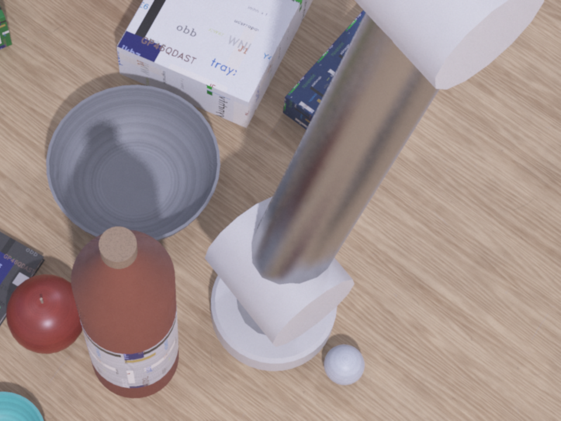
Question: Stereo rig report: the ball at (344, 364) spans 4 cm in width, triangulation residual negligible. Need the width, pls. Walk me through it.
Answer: Real span ≈ 4.0 cm (as stated)
No estimate is needed, so the answer is 4.0 cm.
